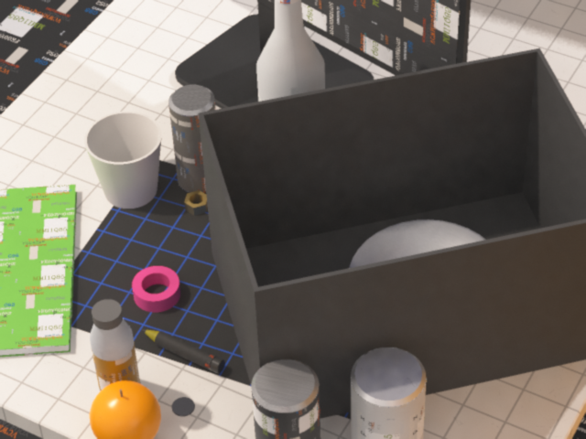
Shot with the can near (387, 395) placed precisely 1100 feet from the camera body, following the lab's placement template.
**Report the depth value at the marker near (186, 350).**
Depth: 5.6 feet.

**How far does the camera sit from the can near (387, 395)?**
About 5 feet, going by the photo. Is 1100 feet a typo?

